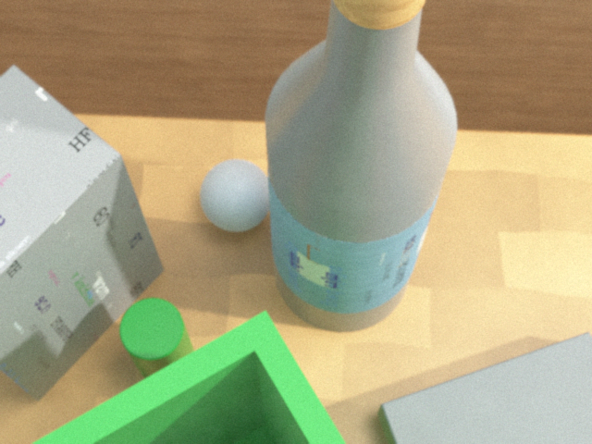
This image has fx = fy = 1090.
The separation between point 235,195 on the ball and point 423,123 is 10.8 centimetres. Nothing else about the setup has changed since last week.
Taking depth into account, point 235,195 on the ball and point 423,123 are 10.8 centimetres apart.
